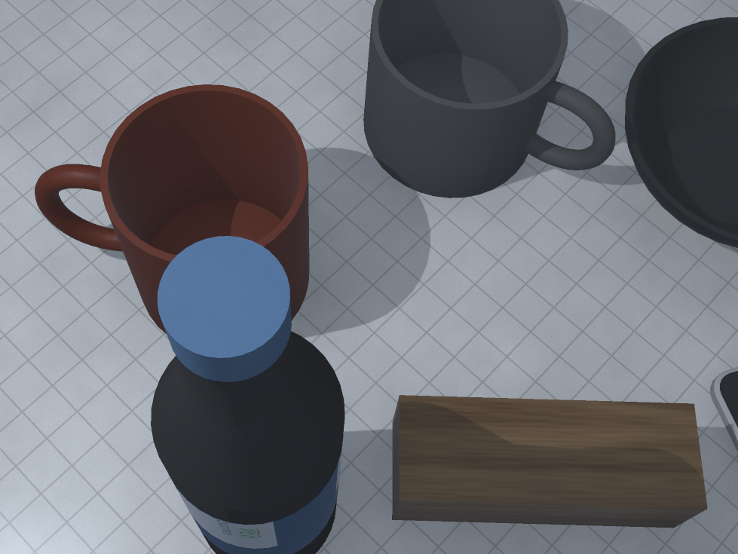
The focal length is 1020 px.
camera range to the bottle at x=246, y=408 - 10.2 in.
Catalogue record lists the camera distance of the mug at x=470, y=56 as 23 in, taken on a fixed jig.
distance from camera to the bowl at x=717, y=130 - 22.5 in.
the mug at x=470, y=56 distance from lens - 23 in.
